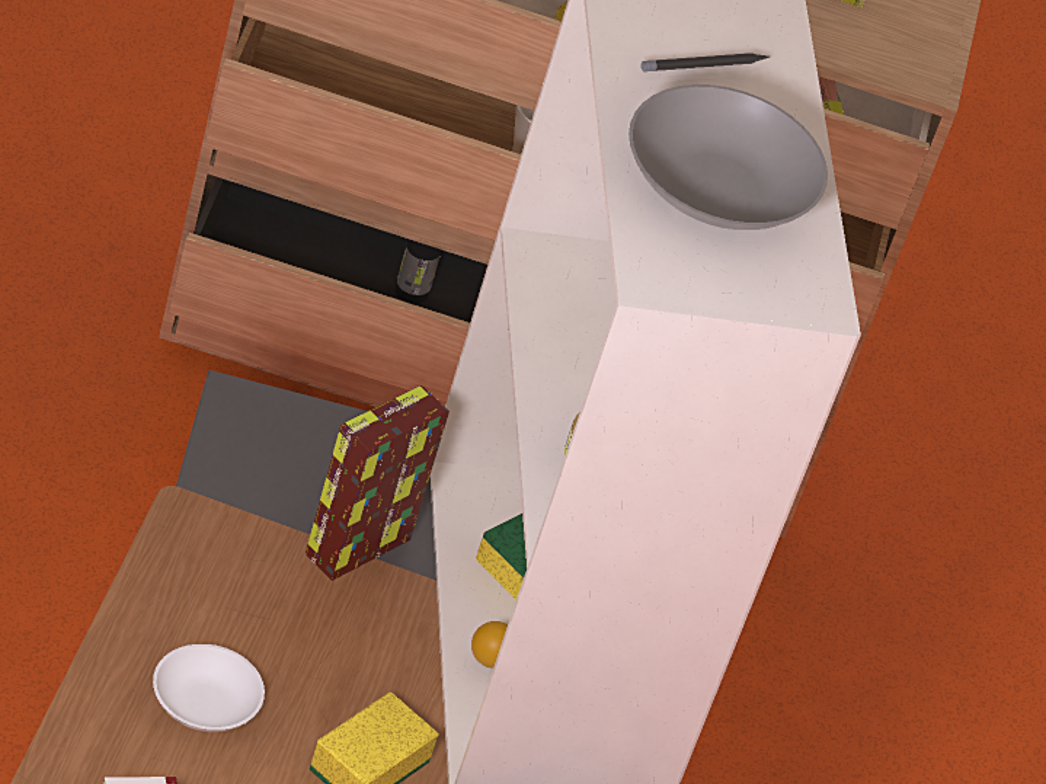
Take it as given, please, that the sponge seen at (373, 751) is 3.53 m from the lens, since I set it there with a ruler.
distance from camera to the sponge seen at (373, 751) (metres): 3.53
